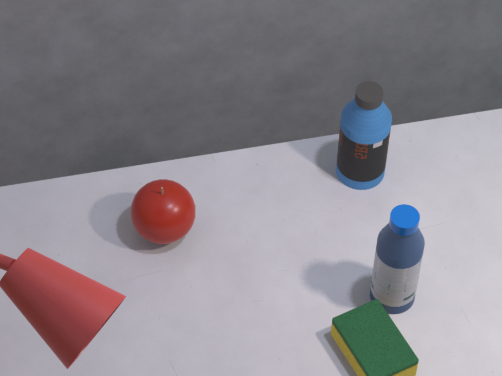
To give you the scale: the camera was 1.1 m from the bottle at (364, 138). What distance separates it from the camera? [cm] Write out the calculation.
Depth ≈ 110.0 cm (from the question)
Answer: 110.0 cm
